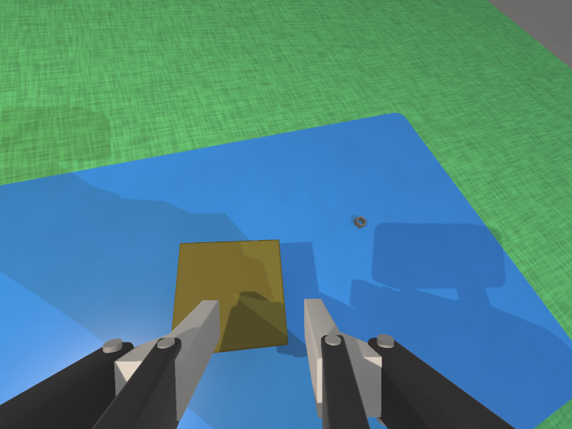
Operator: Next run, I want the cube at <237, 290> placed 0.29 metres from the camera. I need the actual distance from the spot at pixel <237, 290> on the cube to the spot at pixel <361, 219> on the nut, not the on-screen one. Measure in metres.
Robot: Straight line: 0.144 metres.
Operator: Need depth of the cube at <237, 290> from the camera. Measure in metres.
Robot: About 0.138 metres.
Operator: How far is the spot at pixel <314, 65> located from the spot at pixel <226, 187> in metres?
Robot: It's about 0.227 metres.
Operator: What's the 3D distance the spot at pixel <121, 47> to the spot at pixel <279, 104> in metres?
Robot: It's about 0.202 metres.
